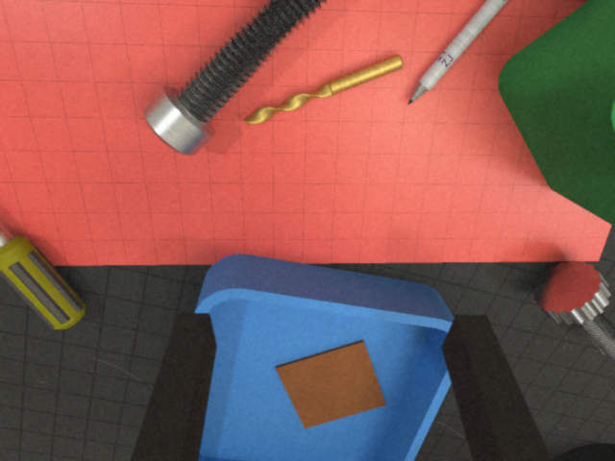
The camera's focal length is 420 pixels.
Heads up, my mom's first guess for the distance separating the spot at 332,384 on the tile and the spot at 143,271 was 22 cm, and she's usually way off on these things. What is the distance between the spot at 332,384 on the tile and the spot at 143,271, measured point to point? Roughly 14.7 cm.
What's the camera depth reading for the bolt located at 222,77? Roughly 18.8 cm.
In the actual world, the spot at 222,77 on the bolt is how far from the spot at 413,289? Roughly 16.2 cm.
